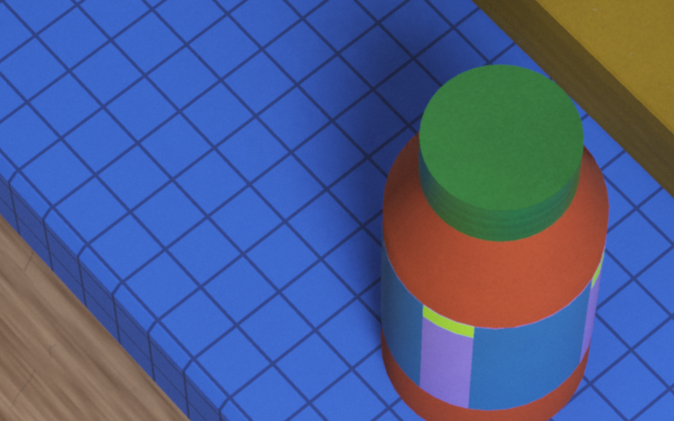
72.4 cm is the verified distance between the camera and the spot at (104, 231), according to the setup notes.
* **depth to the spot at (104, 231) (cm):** 72.4
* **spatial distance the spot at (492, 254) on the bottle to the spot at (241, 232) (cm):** 9.9
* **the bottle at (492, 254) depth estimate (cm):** 63.8
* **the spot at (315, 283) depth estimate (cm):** 71.8
